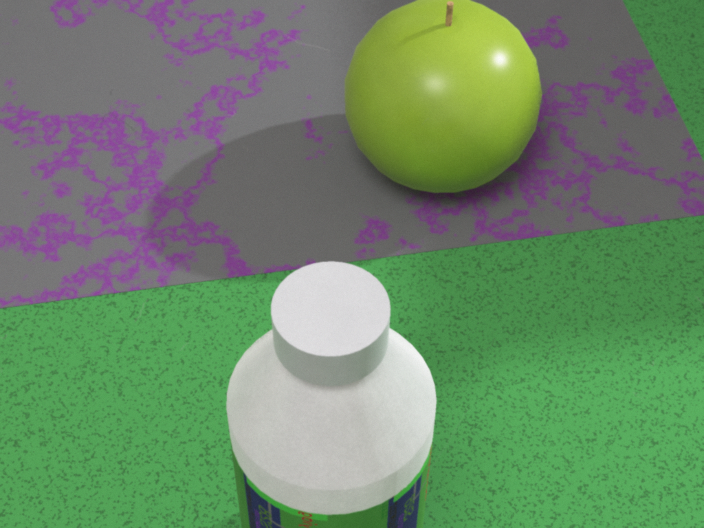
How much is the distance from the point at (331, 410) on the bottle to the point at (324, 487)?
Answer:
~0.022 metres
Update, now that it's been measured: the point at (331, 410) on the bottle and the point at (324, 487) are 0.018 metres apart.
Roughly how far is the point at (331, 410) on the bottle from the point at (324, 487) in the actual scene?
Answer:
0.018 metres
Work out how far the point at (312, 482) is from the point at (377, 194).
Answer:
~0.171 metres
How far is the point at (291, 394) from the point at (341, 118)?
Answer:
~0.2 metres
